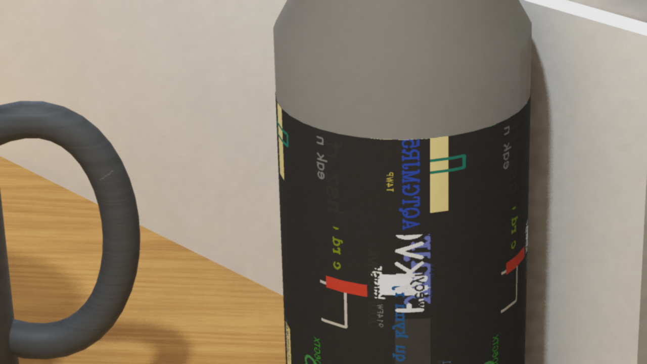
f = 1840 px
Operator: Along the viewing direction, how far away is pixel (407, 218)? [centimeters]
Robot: approximately 43.7 centimetres
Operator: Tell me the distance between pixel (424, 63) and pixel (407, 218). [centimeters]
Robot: approximately 3.9 centimetres
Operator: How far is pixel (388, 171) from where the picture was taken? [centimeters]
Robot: approximately 43.3 centimetres
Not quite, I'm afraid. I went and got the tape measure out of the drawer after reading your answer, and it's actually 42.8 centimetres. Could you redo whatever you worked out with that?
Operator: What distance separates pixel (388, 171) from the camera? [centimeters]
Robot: 42.8 centimetres
